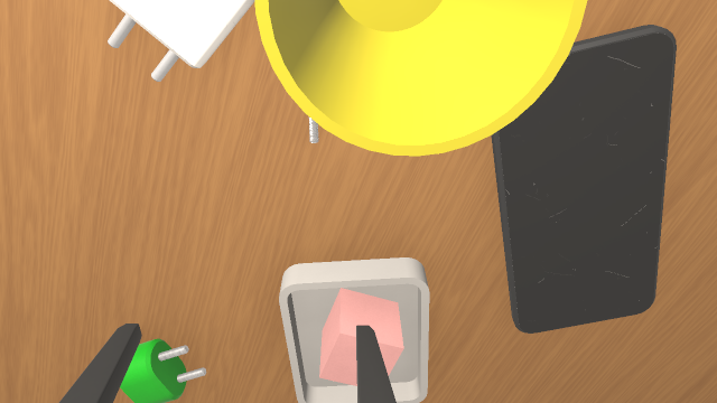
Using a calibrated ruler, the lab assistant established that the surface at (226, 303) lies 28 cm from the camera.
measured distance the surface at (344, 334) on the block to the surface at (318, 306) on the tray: 3.9 cm
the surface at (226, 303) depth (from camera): 28 cm
